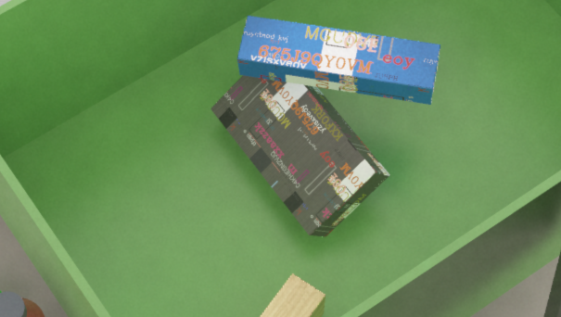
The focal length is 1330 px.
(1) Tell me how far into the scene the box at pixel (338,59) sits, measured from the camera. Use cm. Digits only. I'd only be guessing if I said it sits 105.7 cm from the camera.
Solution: 123.3
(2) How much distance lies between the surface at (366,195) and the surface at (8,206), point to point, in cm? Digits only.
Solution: 33.1
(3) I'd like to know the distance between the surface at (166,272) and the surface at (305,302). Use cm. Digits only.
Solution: 14.7
